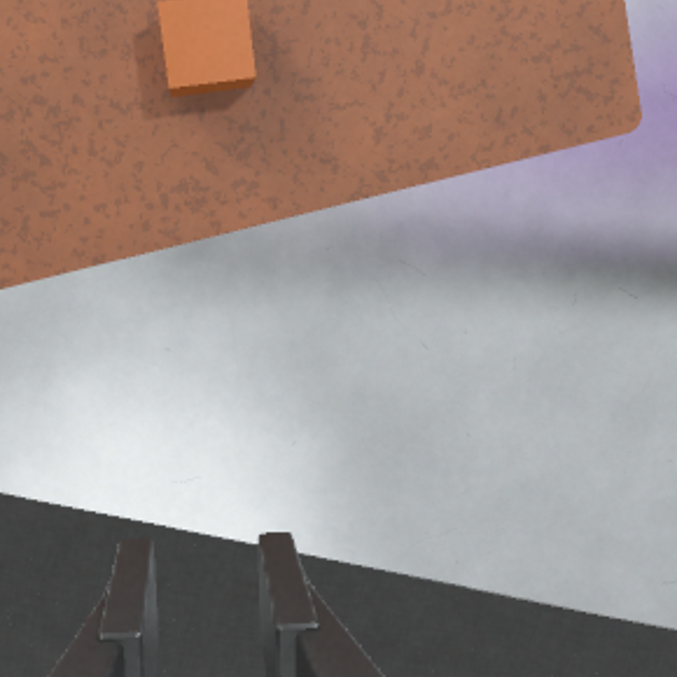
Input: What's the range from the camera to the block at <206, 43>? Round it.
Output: roughly 36 cm
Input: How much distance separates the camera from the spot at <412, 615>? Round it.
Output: roughly 119 cm
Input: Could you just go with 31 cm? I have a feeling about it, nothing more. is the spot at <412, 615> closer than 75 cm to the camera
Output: no
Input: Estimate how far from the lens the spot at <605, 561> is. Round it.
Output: roughly 50 cm
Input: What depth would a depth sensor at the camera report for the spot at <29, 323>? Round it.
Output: roughly 39 cm
